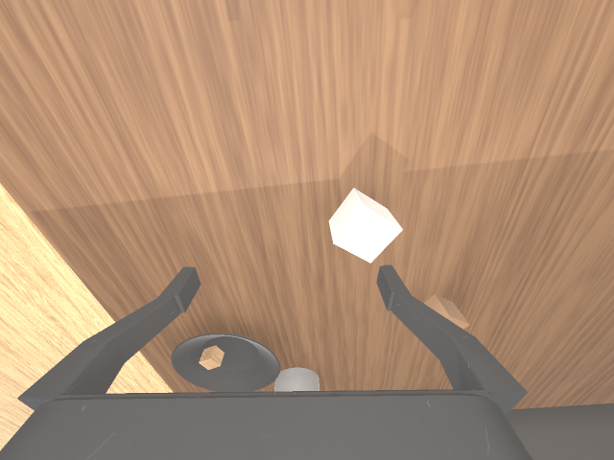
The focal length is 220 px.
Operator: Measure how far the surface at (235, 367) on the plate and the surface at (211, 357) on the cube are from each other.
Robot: 6.7 centimetres
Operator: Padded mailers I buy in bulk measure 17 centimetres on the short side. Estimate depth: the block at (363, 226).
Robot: 19 centimetres
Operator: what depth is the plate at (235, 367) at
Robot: 36.7 centimetres
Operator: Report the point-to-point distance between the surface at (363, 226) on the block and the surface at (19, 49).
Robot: 28.6 centimetres
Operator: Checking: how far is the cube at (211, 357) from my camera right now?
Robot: 31.9 centimetres
